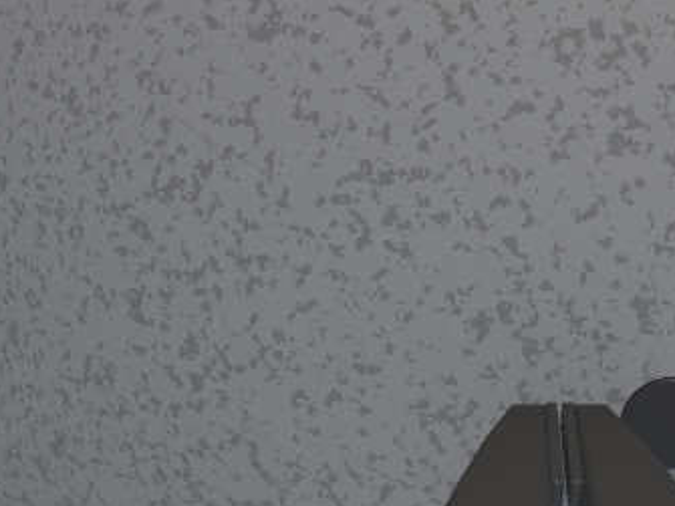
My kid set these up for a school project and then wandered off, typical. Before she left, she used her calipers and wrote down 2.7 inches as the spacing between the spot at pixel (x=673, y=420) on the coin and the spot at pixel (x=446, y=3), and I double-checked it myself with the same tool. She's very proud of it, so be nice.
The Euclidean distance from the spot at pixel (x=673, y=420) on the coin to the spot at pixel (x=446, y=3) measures 2.7 inches.
